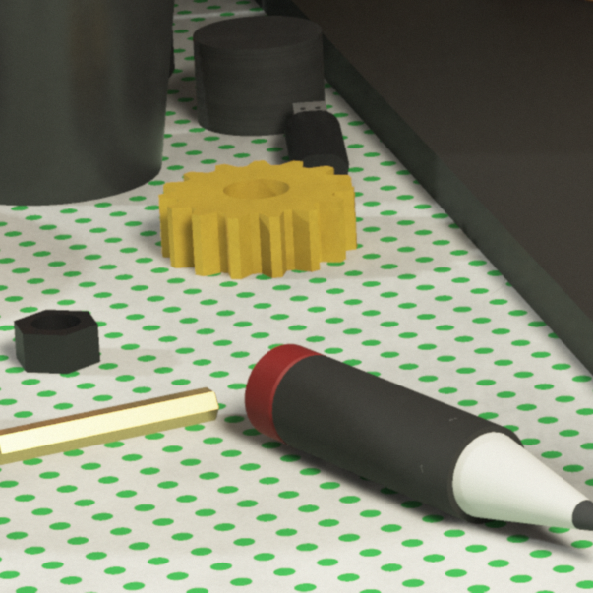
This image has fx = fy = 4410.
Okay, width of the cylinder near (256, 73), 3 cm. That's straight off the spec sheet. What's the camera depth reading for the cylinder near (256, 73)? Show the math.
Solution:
Actual span ≈ 3.0 cm (from the question)
Edges: (195, 79), (322, 72)
Apparent span = √((322 - 195)² + (79 - 72)²) = 127 px
Depth = focal length × actual span / apparent span = 4410 × 3.0 / 127 = 104.2 cm
